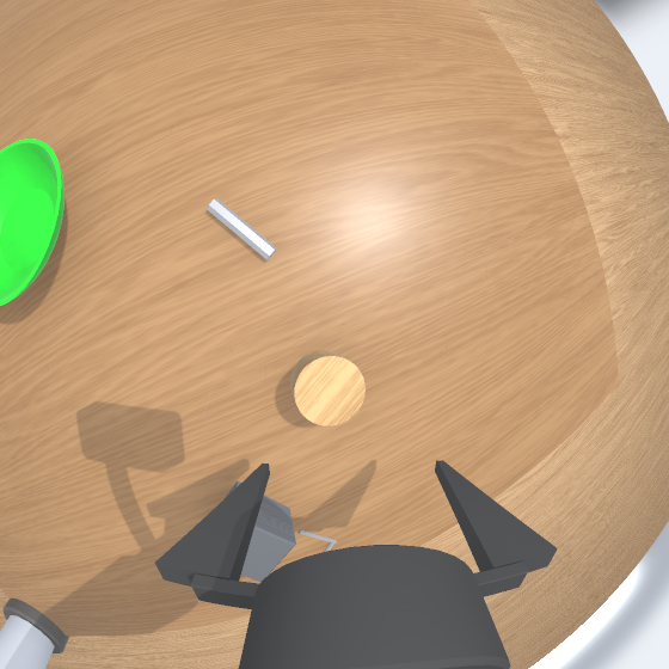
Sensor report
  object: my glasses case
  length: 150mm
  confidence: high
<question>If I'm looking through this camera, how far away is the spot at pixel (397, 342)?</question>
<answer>205mm</answer>
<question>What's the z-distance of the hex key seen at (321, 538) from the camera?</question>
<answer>203mm</answer>
